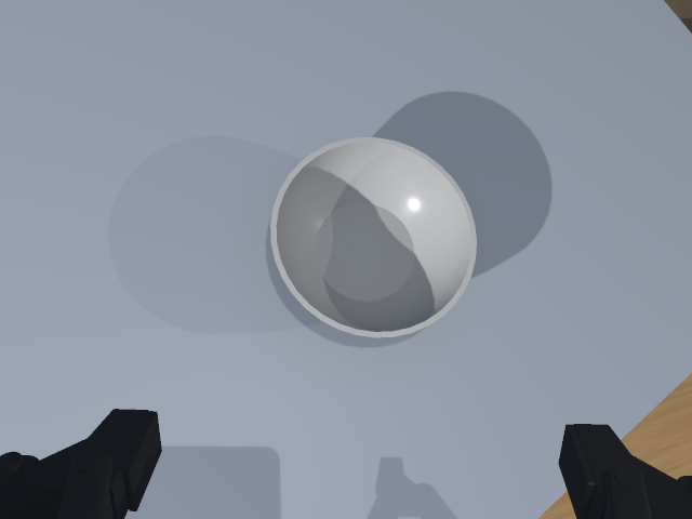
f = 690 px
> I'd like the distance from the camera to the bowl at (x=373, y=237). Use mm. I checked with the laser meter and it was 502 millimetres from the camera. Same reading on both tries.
502 millimetres.
